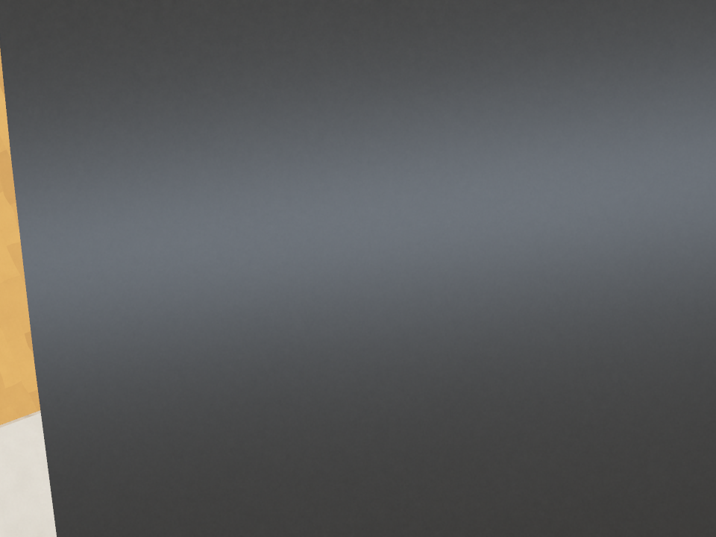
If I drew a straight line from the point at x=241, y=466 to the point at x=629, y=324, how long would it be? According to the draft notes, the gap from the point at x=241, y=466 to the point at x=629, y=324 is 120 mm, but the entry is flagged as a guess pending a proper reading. 47 mm.
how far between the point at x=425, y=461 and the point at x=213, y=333 29 mm.
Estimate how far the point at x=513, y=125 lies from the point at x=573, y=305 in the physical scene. 22 mm.
